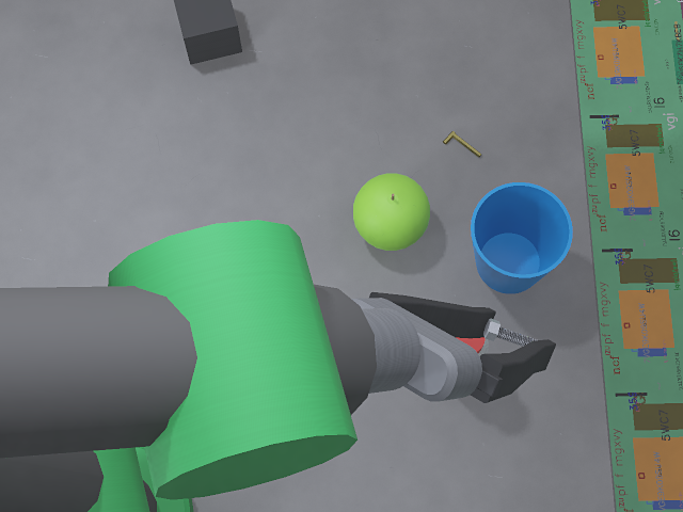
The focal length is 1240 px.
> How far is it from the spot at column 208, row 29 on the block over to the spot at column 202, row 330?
~661 mm
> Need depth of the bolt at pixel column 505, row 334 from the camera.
~822 mm
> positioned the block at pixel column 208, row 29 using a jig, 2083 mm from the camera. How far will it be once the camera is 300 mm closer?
1783 mm
